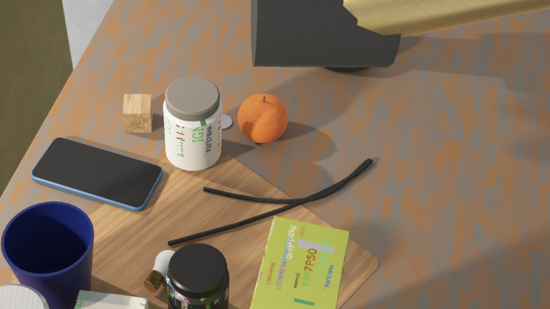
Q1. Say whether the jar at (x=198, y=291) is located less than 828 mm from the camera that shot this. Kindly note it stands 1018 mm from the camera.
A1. No

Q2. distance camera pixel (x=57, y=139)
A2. 1322 mm

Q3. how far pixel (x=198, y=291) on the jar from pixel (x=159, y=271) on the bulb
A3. 143 mm

